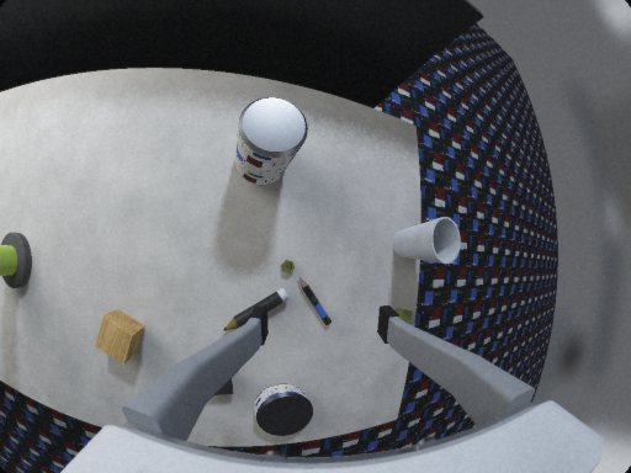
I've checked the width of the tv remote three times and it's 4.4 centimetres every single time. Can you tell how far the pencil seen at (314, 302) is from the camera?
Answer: 33.2 centimetres.
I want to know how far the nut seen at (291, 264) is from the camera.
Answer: 32.6 centimetres.
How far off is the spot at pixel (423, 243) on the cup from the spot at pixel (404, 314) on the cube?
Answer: 13.1 centimetres.
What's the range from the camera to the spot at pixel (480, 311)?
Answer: 157.4 centimetres.
